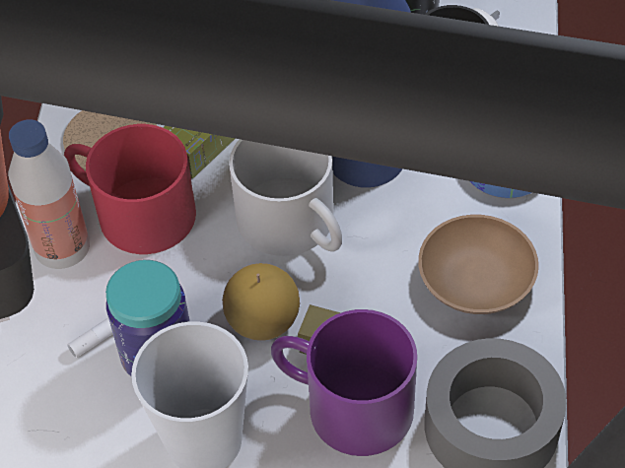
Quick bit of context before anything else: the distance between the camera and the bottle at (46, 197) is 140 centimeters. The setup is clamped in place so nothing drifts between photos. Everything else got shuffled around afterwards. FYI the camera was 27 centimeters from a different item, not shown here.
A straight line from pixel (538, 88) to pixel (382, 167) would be 96 centimeters long.
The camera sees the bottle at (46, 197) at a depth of 140 centimeters.
